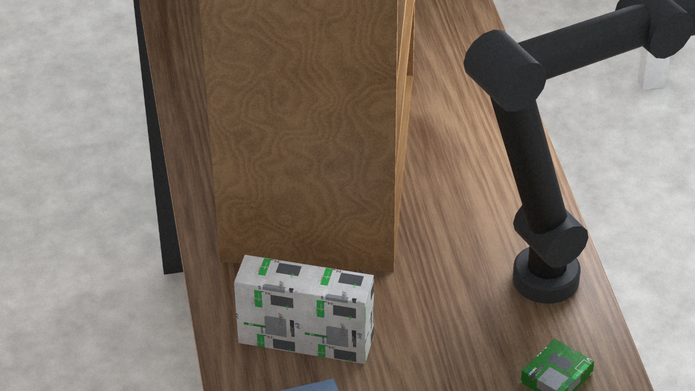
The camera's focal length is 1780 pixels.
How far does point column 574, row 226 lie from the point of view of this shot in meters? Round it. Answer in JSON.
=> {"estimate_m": 2.6}
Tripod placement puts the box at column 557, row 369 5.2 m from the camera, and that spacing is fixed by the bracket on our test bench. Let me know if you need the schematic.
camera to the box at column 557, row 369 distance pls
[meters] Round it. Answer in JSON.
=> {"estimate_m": 5.2}
